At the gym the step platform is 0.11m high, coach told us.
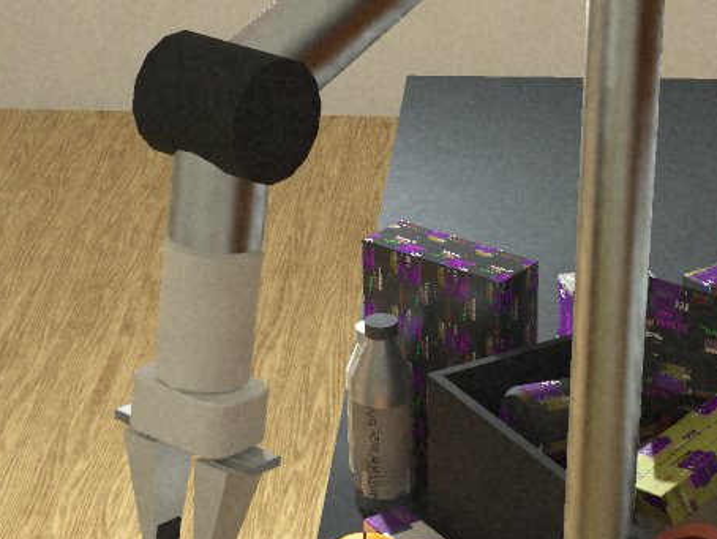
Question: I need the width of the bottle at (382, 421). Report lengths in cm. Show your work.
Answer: Depth: about 194.8 cm
Edge pixels: (353, 414), (413, 412)
Size in the image = sqrt((413 - 353)^2 + (414 - 412)^2) = 60 px
Focal length: about 2140 px
Real size = depth * size in the image / focal length = 194.8 * 60 / 2140 = 5.5 cm
